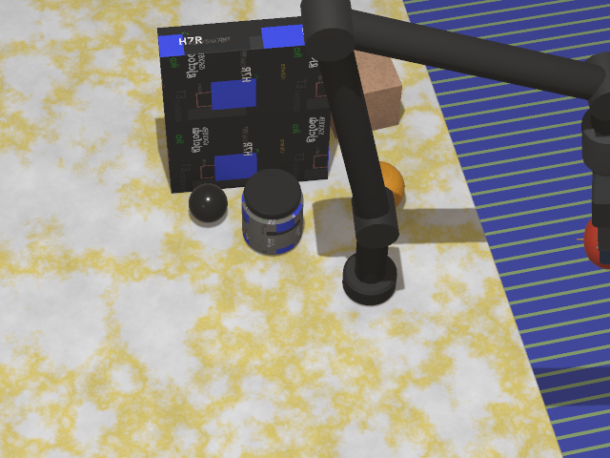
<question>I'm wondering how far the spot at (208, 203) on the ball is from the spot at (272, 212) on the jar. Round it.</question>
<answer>The spot at (272, 212) on the jar and the spot at (208, 203) on the ball are 0.1 meters apart.</answer>
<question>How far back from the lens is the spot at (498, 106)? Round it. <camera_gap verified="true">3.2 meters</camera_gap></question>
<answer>Seen from the camera, the spot at (498, 106) lies at a depth of 3.2 meters.</answer>
